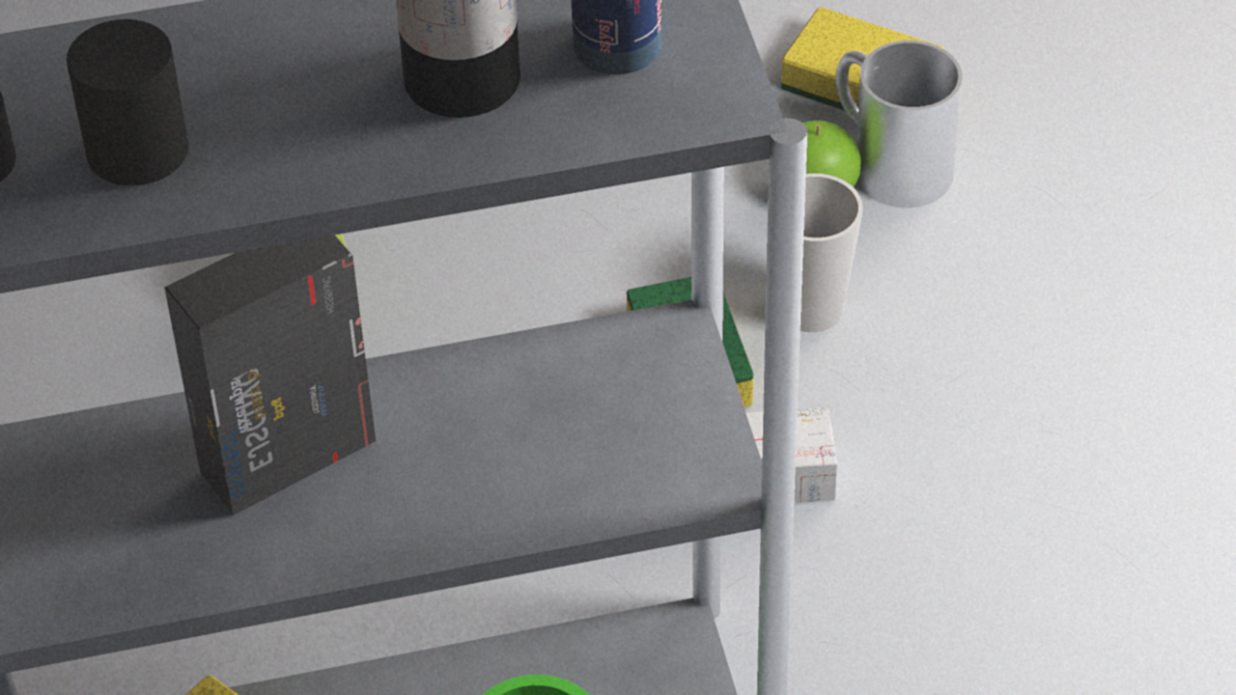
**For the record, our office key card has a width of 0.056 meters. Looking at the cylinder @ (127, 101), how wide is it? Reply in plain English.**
Something like 0.05 meters.

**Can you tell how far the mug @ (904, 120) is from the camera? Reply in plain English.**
The camera is 2.3 meters from the mug @ (904, 120).

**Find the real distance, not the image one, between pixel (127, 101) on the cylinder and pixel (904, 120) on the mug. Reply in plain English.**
approx 0.93 meters

